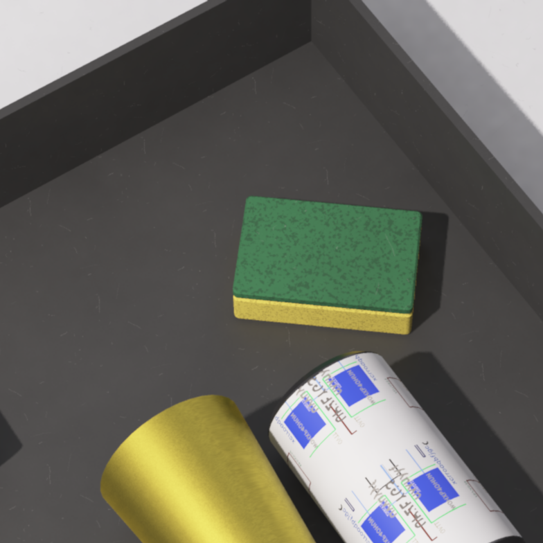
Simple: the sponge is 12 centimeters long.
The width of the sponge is 8.5 centimeters.
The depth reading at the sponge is 153.8 centimeters.
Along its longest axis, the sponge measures 12 centimeters.
